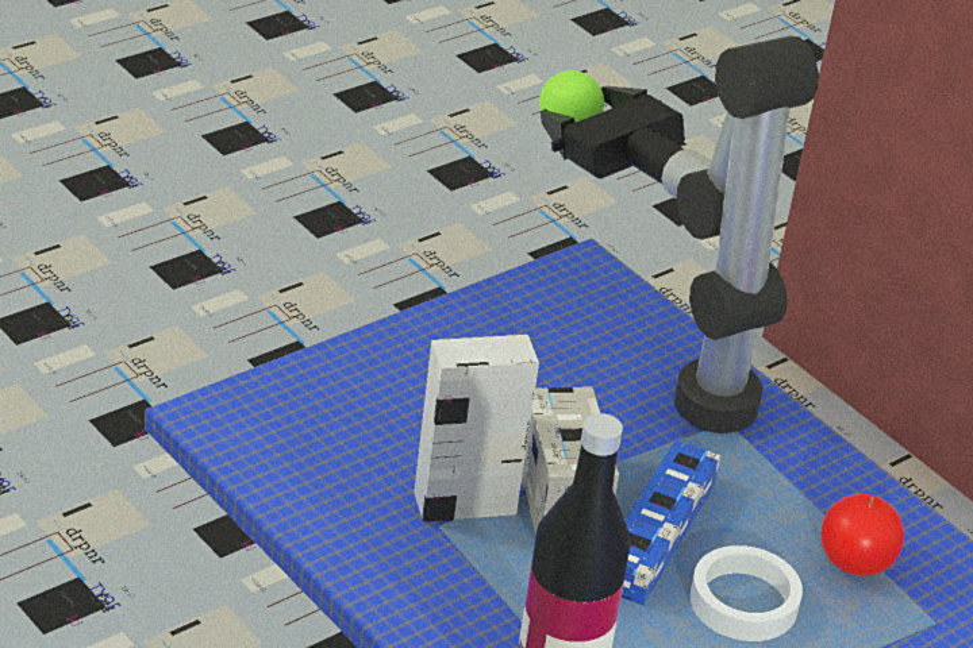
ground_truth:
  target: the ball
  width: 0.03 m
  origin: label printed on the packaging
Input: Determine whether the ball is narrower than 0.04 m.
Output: yes
